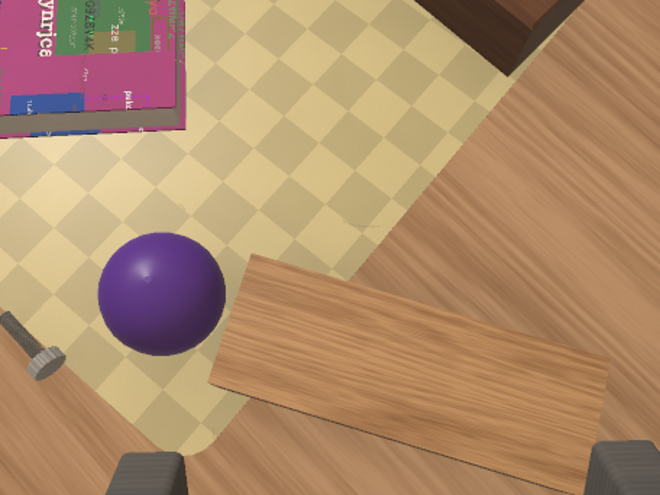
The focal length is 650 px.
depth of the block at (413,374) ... 7.9 inches
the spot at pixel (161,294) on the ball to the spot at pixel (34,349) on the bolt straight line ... 2.3 inches
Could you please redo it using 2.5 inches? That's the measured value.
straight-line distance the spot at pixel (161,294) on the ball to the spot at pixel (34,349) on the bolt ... 2.5 inches
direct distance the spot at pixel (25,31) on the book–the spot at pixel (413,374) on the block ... 7.8 inches
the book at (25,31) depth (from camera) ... 10 inches
